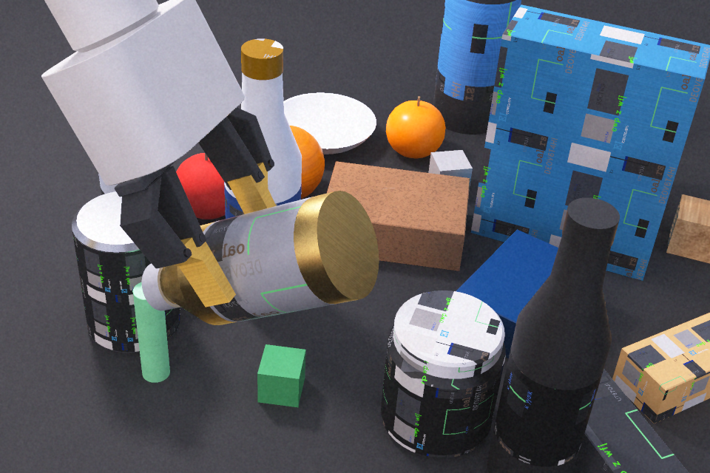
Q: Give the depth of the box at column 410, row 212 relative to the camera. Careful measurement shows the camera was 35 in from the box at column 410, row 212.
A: 35 in
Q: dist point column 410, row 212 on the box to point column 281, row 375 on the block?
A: 9 in
